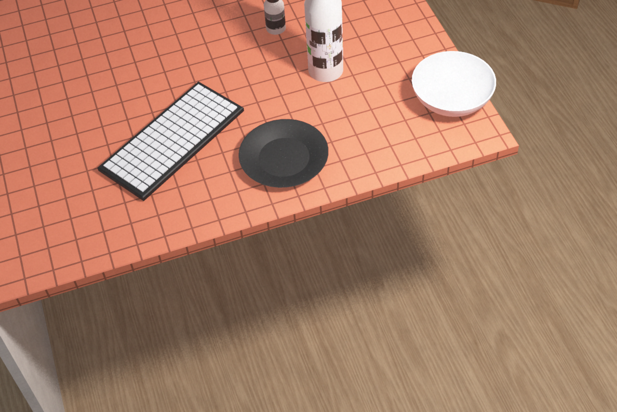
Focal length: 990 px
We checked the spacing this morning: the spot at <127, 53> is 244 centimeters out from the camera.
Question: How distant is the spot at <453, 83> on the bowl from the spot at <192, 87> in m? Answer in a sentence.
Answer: The spot at <453, 83> on the bowl and the spot at <192, 87> are 0.61 m apart.

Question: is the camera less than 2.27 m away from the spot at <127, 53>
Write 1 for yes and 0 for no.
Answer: 0

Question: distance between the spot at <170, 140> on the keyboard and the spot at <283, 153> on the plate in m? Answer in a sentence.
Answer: The straight-line distance between the spot at <170, 140> on the keyboard and the spot at <283, 153> on the plate is 0.26 m.

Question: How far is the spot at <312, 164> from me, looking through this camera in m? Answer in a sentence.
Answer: The spot at <312, 164> has a depth from the camera of 2.18 m.

